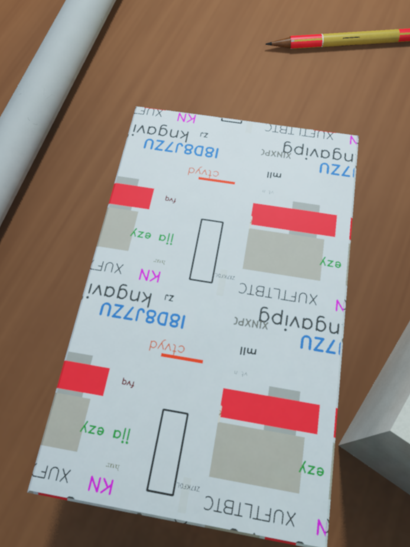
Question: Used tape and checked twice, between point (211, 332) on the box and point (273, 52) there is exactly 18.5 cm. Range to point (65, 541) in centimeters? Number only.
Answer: 19.8

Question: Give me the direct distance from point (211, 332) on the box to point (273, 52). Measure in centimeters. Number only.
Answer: 18.5

